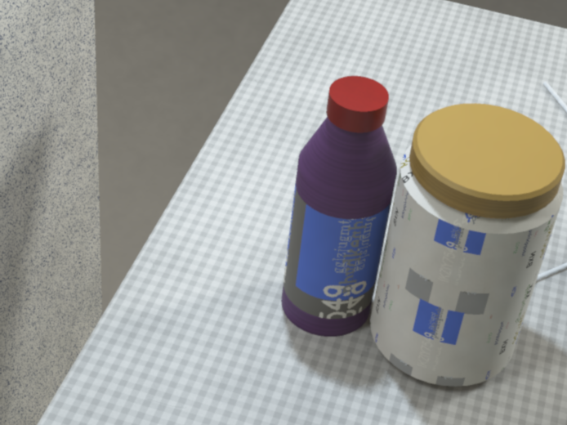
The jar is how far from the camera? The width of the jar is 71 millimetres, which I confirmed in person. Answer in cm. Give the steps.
True size = 7.1 cm, as given
Edge pixels: (388, 229), (542, 260)
Size in the image = √((542 − 388)² + (260 − 229)²) = 157 px
Focal length ≈ 1160 px
Depth = focal length × true size ÷ size in the image = 1160 × 7.1 ÷ 157 = 52.5 cm
